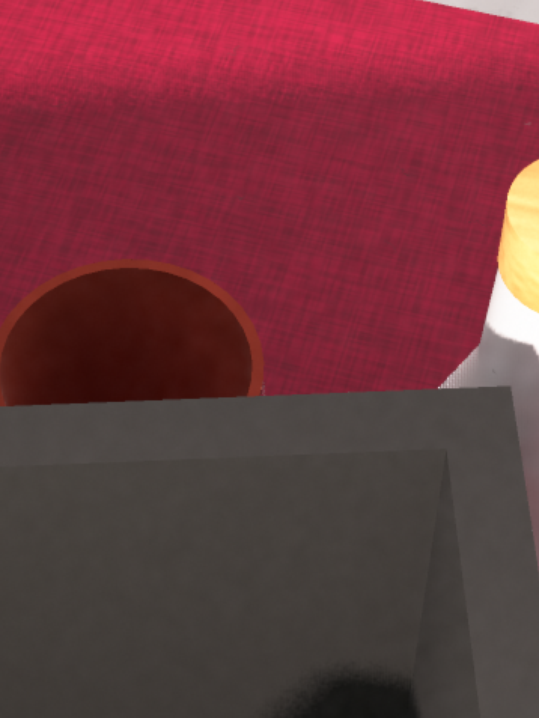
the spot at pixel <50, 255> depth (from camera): 69.7 cm
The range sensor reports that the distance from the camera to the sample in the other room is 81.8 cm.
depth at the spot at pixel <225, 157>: 72.3 cm
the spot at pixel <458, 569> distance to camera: 37.6 cm
